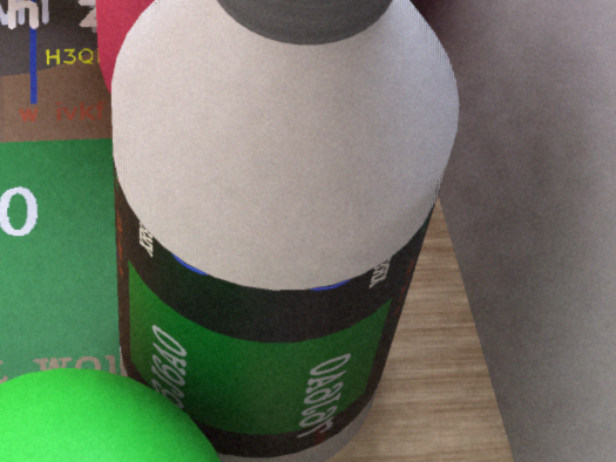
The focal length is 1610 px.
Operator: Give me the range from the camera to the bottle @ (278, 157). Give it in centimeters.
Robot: Roughly 25.5 centimeters
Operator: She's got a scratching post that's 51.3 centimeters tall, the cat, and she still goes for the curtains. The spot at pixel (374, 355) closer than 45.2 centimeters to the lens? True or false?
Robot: True
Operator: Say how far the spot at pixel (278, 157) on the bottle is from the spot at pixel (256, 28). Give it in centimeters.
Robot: Roughly 2.4 centimeters
